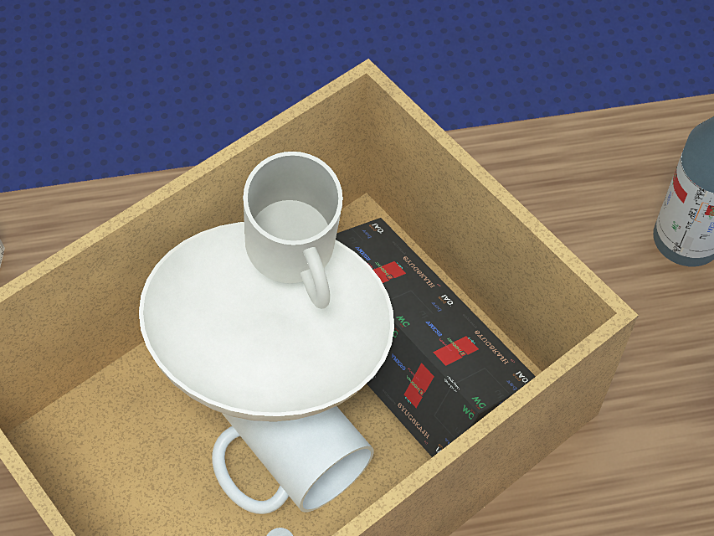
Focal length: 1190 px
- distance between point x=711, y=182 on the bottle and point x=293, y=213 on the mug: 33 cm
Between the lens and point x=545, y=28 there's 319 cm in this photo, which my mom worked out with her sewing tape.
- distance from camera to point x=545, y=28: 319 cm
